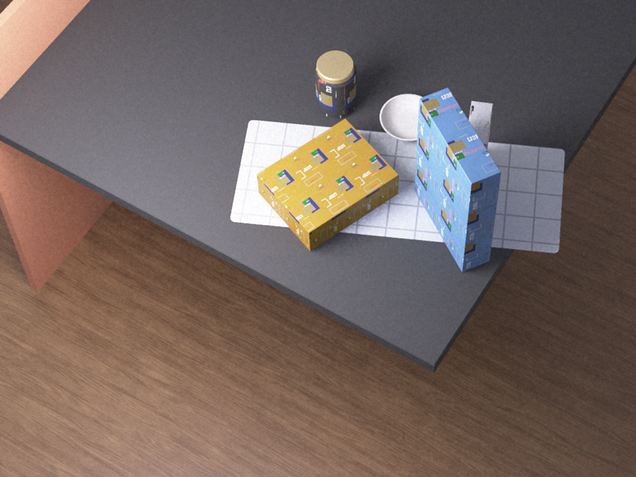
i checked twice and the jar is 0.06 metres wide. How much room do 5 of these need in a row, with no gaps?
0.3 metres.
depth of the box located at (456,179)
2.07 metres.
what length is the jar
0.11 metres.
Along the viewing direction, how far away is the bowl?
2.35 metres.
